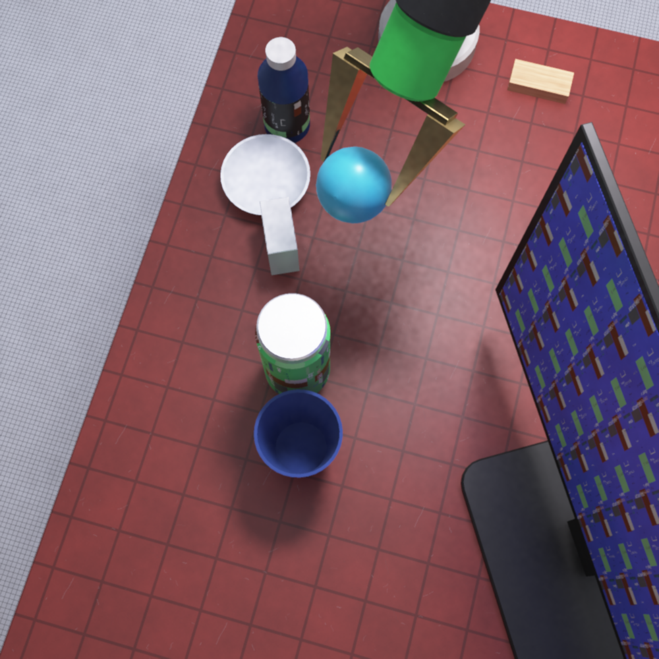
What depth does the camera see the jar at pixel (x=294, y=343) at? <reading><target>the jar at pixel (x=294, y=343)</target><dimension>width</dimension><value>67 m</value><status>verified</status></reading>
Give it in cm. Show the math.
67 m can't be right, so I'll go by the picture.
True size ≈ 6.7 cm
Edge pixels: (257, 344), (329, 342)
Size in the image = sqrt((329 - 257)^2 + (344 - 342)^2) = 72 px
Focal length ≈ 900 px
Distance = focal length * true size / size in the image = 900 * 6.7 / 72 = 83.8 cm
